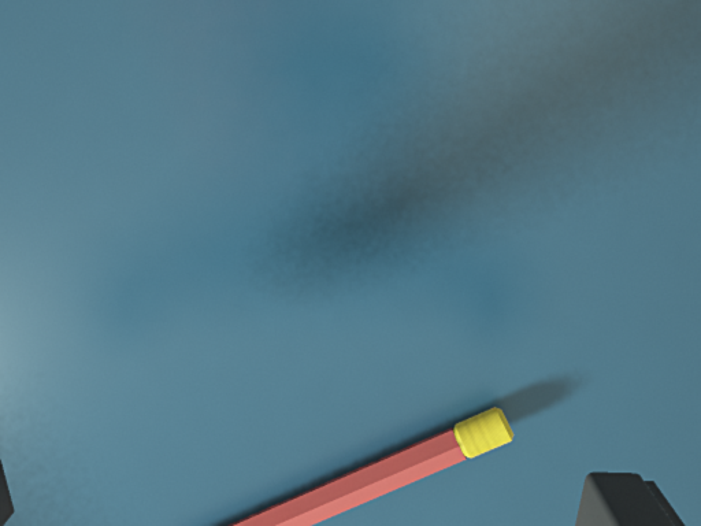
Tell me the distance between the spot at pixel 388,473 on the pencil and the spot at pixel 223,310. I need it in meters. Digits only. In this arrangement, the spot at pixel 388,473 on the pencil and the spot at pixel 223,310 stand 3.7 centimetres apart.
0.037

